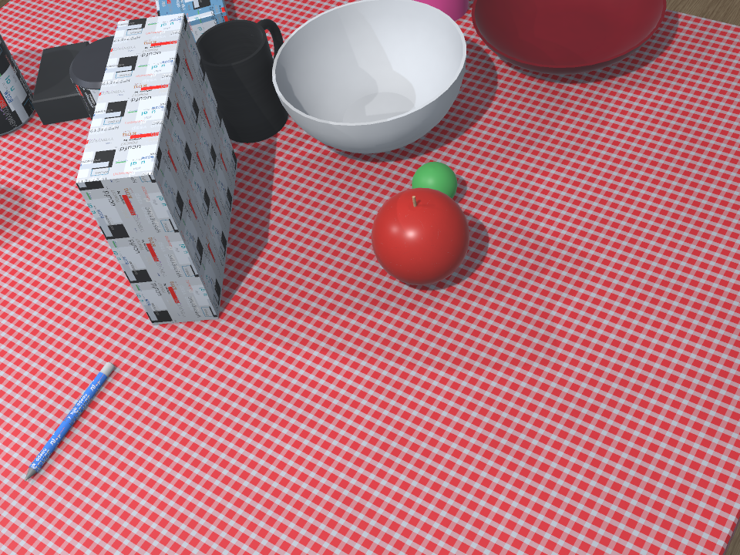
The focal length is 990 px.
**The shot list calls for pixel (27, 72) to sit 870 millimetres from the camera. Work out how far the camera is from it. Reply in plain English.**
Roughly 1096 millimetres.

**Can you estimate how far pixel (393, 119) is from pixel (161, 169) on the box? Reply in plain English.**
Straight line: 219 millimetres.

